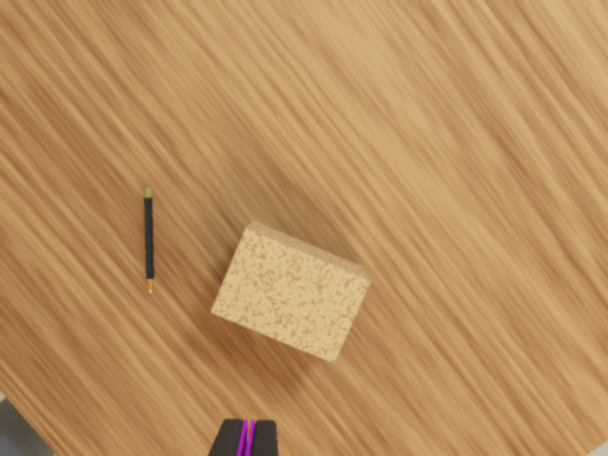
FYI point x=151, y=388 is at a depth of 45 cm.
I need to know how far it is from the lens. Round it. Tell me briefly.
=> The depth of point x=151, y=388 is 45 cm.
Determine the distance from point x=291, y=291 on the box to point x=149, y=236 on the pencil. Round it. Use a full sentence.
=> The vector from point x=291, y=291 on the box to point x=149, y=236 on the pencil has a length of 14 cm.
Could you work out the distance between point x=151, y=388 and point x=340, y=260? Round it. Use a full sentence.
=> The segment joining point x=151, y=388 and point x=340, y=260 has a length of 20 cm.
